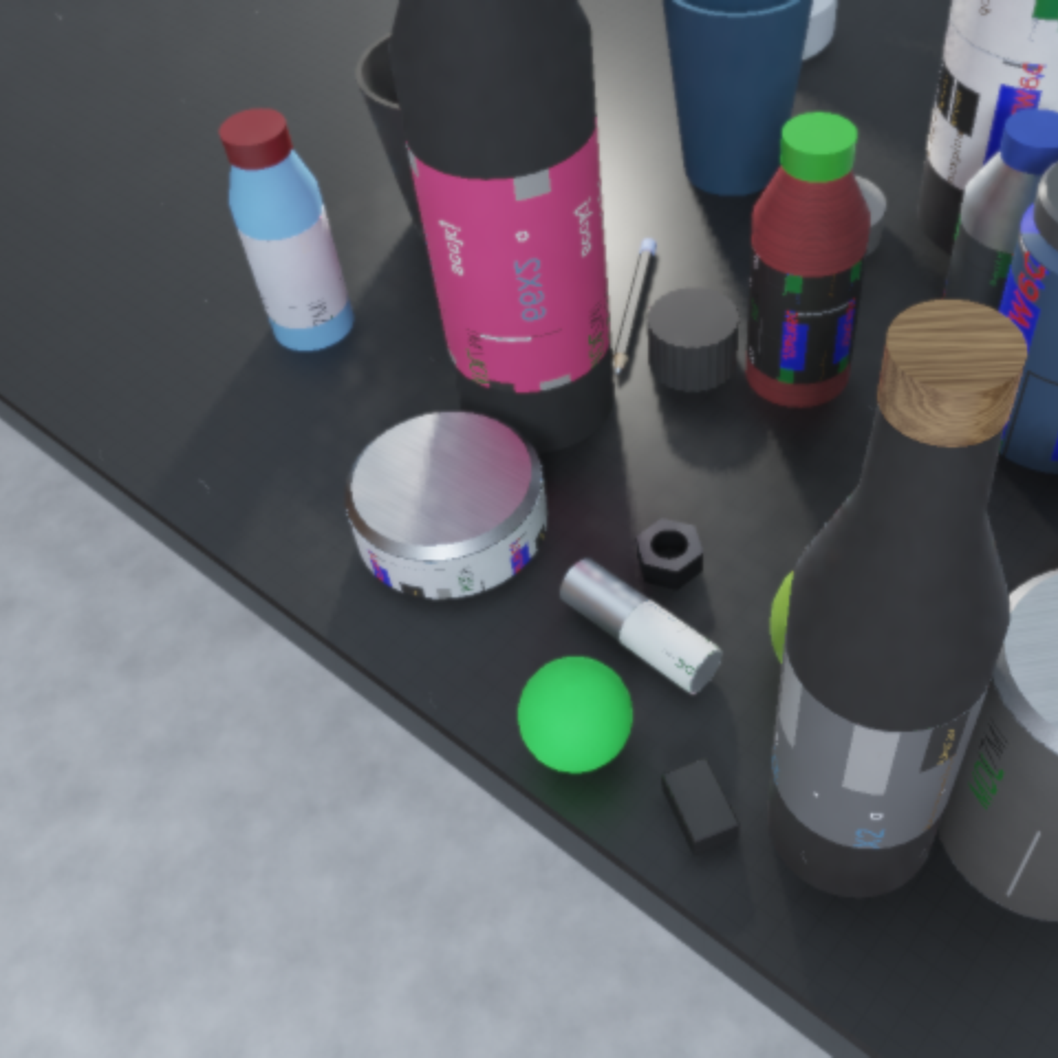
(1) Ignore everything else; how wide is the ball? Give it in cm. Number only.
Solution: 4.1
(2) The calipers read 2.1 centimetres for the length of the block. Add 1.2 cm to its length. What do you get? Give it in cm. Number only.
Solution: 3.3
